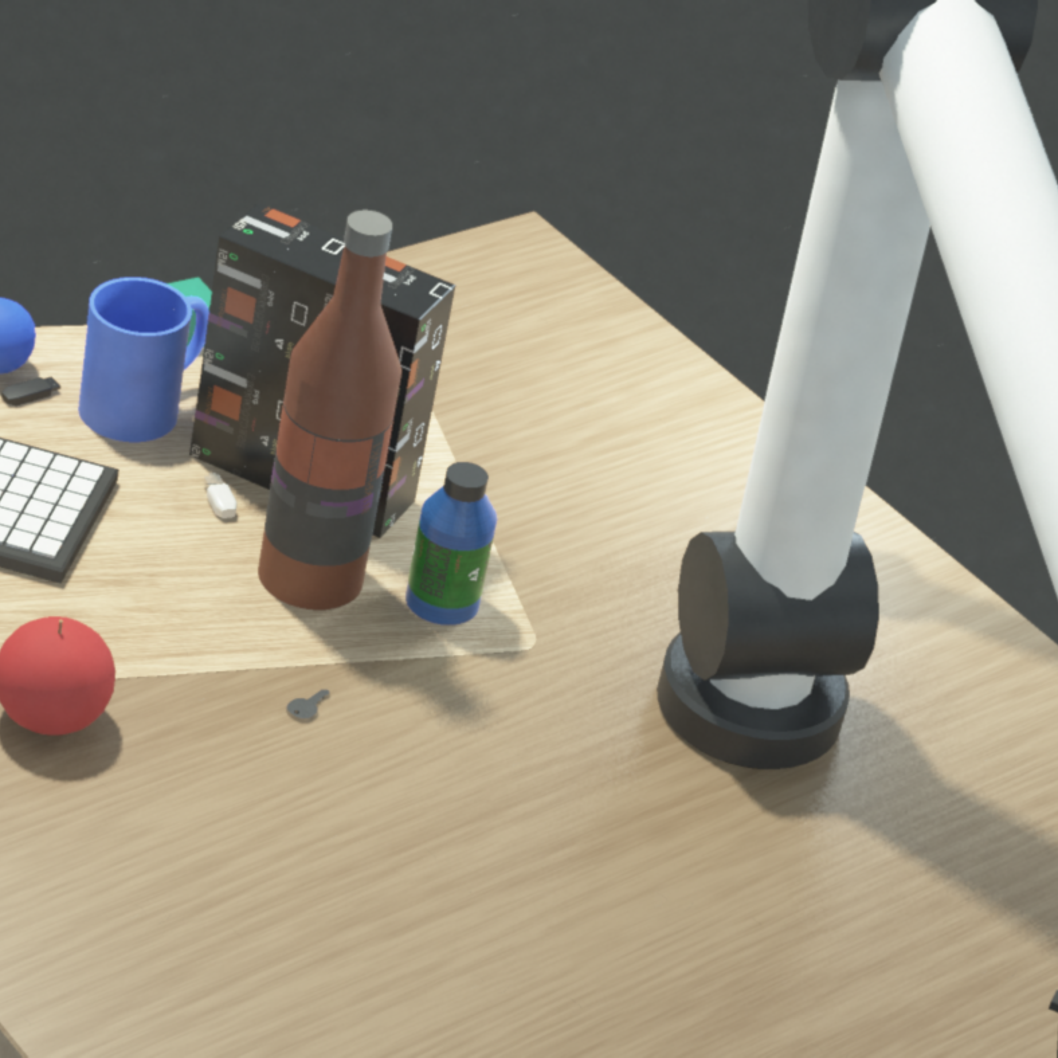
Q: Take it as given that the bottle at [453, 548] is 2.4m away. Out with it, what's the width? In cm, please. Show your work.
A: Distance ≈ 240.0 cm (as stated)
Edge pixels: (417, 535), (491, 550)
Apparent size = √((491 − 417)² + (550 − 535)²) = 76 px
Focal length ≈ 3380 px
Actual size = distance × apparent size / focal length = 240.0 × 76 / 3380 = 5.4 cm
